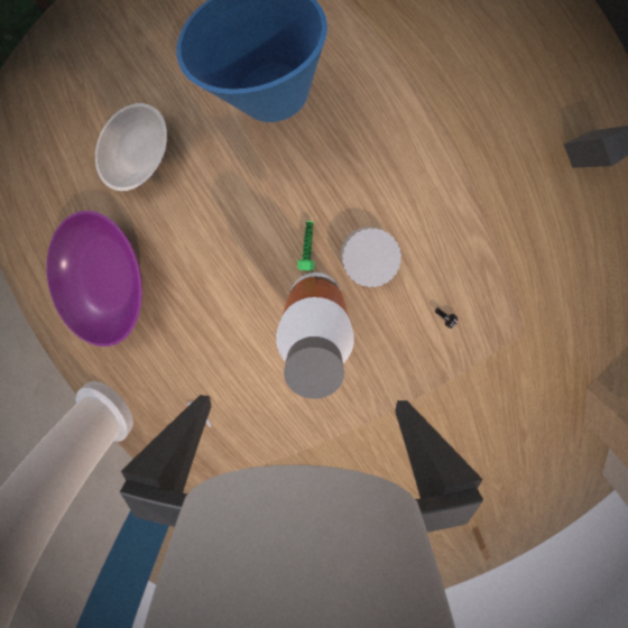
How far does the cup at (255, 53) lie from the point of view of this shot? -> About 16.9 cm.
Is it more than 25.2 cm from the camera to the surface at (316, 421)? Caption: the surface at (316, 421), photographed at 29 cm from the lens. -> Yep.
